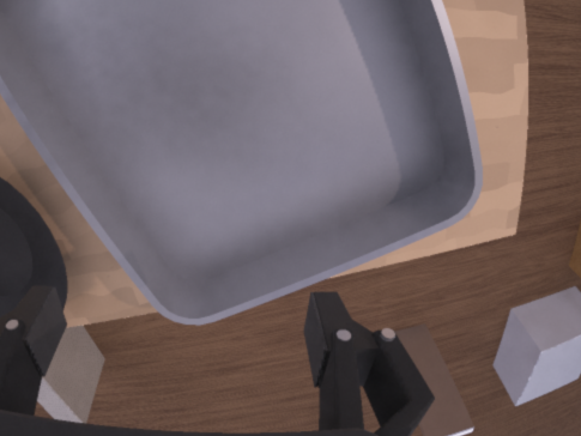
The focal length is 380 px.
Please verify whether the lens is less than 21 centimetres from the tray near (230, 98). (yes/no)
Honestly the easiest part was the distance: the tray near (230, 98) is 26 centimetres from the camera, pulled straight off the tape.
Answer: no
